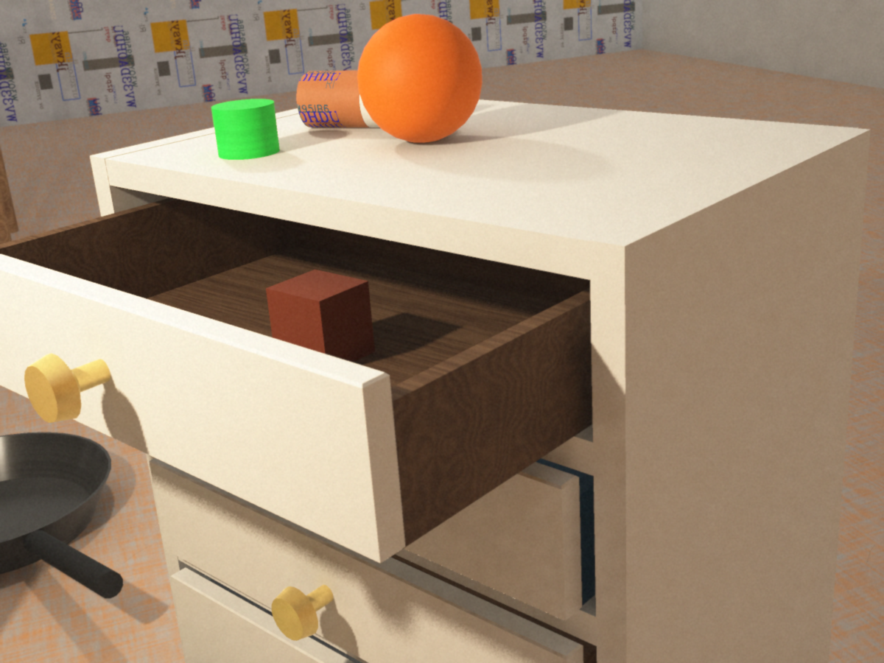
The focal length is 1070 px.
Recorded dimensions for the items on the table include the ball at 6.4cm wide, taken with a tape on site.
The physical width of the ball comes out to 6.4cm.
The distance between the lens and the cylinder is 56.2cm.
